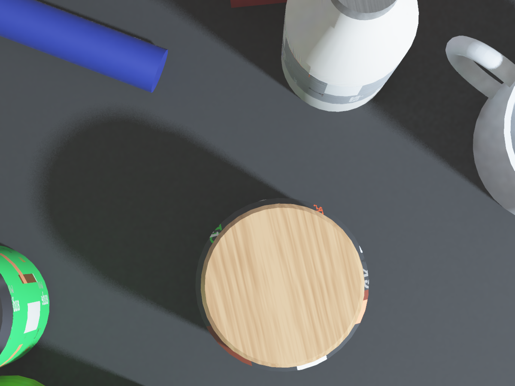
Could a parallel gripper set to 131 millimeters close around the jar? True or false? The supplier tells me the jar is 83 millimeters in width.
true
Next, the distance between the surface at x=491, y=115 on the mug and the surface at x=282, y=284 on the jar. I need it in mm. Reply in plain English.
It comes to 148 millimeters.
